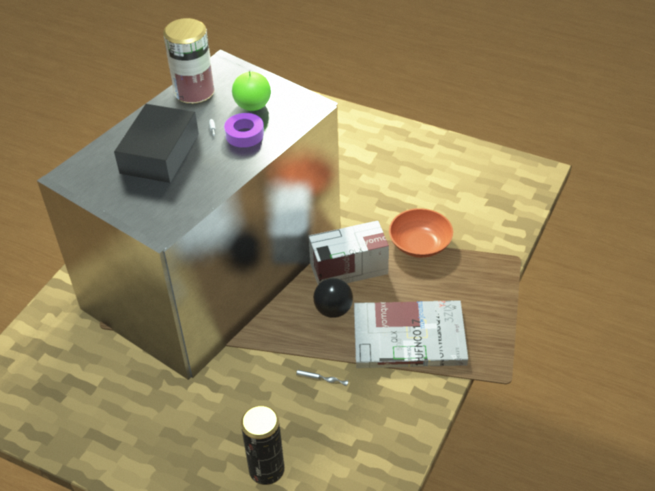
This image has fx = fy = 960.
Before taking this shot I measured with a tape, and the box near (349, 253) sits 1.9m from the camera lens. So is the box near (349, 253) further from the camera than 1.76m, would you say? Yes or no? Yes
